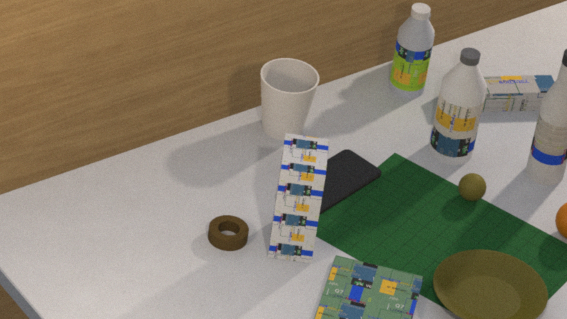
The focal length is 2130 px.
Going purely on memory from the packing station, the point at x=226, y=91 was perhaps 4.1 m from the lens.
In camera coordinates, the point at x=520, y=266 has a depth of 3.1 m.
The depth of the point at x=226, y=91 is 3.6 m.
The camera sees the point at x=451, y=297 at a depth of 3.1 m.
